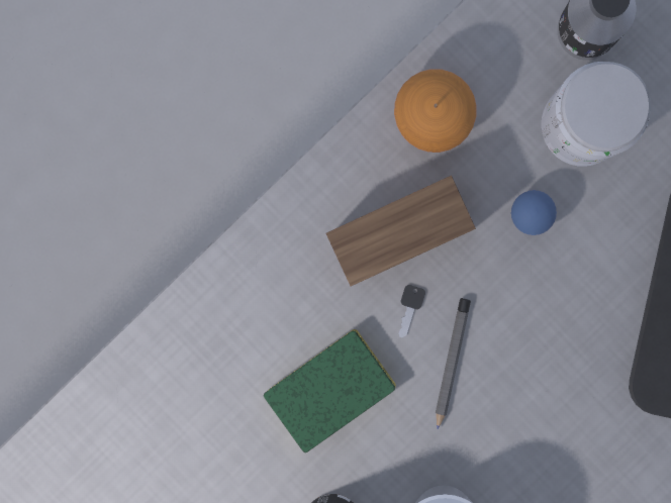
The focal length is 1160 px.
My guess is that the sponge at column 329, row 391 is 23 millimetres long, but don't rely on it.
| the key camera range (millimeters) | 1035 |
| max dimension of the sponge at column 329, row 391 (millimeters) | 101 |
